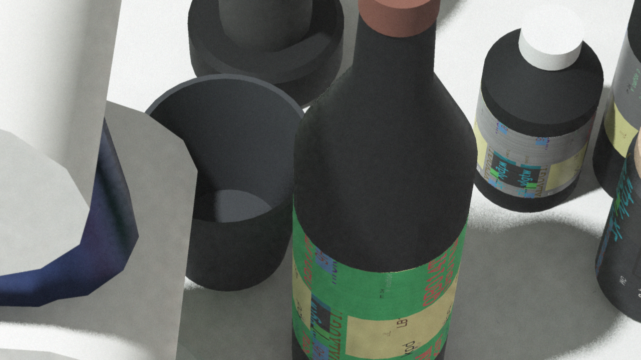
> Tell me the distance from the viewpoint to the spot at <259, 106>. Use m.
0.886 m
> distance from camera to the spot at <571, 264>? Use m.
0.923 m
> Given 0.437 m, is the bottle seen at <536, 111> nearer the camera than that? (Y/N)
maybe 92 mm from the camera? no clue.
N
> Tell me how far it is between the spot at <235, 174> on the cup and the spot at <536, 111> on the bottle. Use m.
0.165 m
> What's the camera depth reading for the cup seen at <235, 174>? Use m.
0.93 m
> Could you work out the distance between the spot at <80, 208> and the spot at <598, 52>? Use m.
0.511 m
